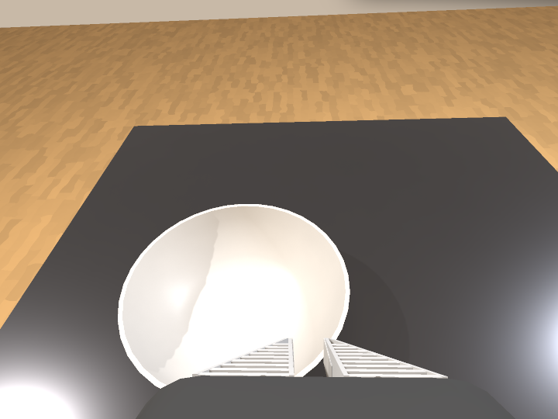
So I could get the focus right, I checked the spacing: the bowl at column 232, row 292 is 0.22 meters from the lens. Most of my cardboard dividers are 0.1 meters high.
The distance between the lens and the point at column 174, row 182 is 0.311 meters.
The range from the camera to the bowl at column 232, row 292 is 0.22 meters.
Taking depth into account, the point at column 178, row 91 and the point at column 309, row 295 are 2.042 meters apart.
